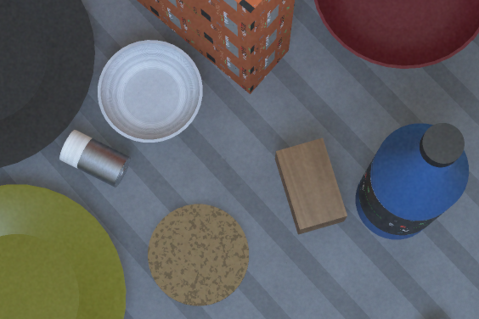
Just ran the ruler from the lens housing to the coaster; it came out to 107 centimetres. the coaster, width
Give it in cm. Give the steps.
Depth = 107.0 cm (as stated)
Edge pixels: (148, 255), (248, 255)
Size in pixels = 248 - 148 = 100 px
Focal length ≈ 1230 px
Real size = depth × size in pixels / focal length = 107.0 × 100 / 1230 = 8.7 cm
